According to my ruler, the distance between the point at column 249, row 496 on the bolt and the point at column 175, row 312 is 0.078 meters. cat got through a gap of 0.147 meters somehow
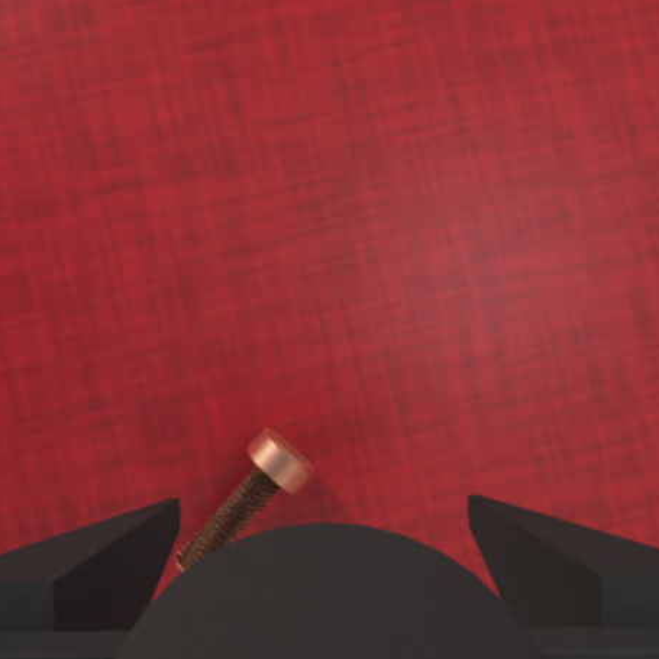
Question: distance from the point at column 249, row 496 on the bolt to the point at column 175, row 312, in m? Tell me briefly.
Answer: It's 0.078 meters, as stated.

